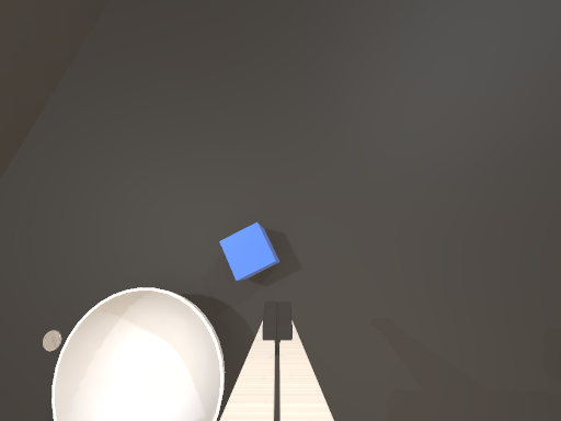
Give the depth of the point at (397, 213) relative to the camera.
around 319 millimeters
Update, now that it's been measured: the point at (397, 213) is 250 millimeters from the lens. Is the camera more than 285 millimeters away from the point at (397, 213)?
nope
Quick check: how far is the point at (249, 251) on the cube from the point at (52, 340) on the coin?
around 221 millimeters
